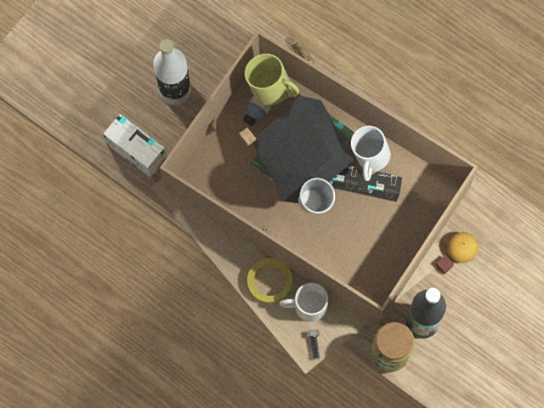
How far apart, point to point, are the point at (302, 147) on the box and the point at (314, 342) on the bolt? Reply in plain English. That's roughly 0.45 m.
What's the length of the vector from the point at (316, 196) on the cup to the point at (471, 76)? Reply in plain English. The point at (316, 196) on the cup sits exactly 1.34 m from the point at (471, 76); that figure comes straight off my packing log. According to the information above, 1.34 m.
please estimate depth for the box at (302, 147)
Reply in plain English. 3.84 m from the camera.
